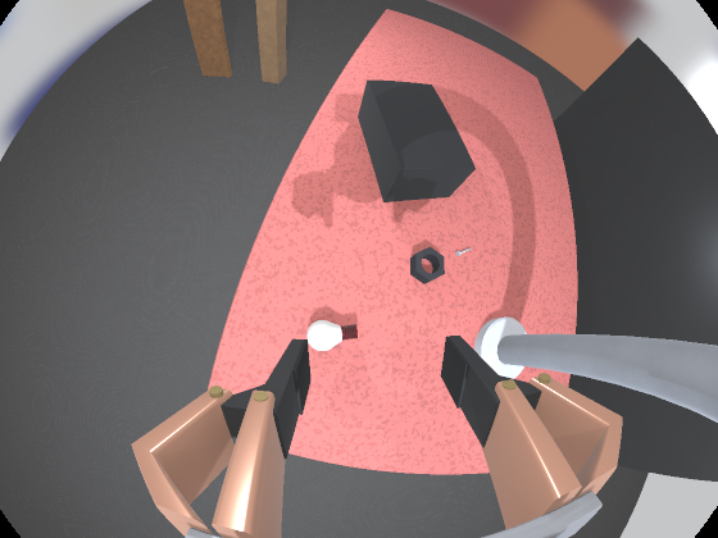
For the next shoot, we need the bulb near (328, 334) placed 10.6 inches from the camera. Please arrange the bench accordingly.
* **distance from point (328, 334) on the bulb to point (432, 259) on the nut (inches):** 6.4
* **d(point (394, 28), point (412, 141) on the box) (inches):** 21
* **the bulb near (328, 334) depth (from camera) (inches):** 10.5
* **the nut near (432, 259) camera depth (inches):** 13.2
